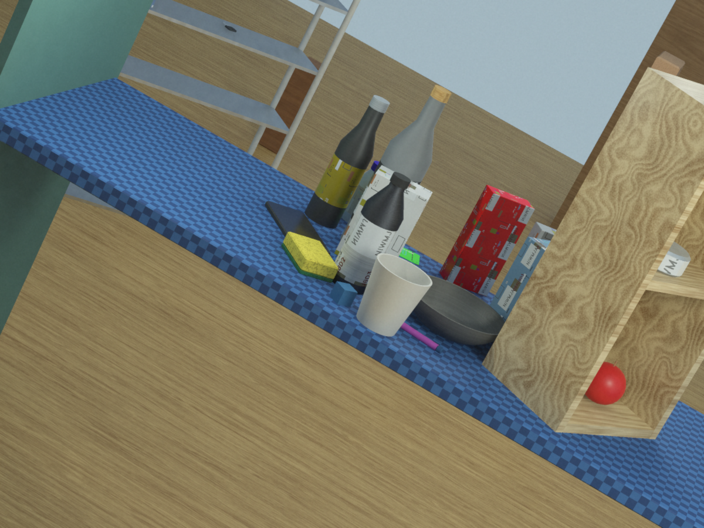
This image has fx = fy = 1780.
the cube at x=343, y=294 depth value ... 9 feet.
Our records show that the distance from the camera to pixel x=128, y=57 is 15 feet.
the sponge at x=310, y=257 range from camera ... 9 feet.
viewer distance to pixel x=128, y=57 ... 15 feet.
